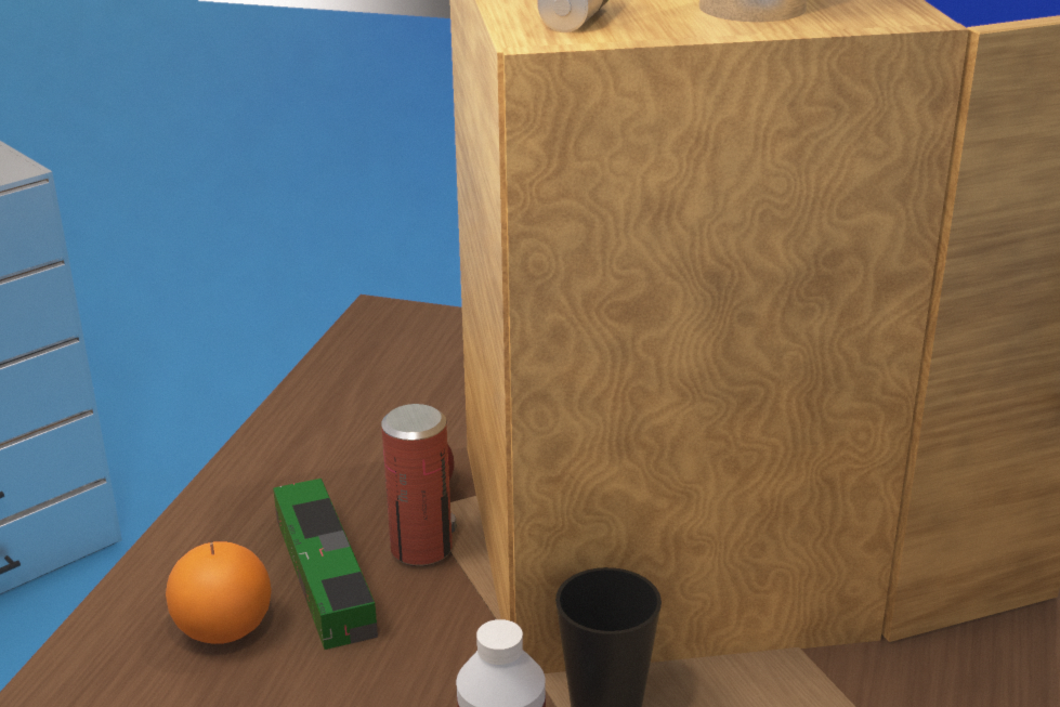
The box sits 116.2 cm from the camera.
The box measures 4.8 cm across.
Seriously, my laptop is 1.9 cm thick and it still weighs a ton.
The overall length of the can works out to 14 cm.
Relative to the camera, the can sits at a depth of 116.7 cm.
